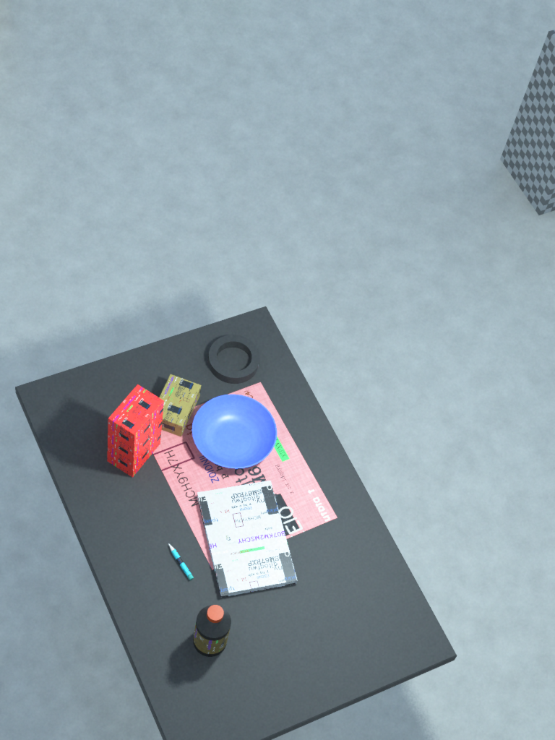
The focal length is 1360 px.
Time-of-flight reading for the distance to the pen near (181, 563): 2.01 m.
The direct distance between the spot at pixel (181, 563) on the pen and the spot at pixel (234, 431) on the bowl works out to 0.24 m.
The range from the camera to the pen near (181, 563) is 2.01 m.
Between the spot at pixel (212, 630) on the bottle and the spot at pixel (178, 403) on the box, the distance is 0.4 m.
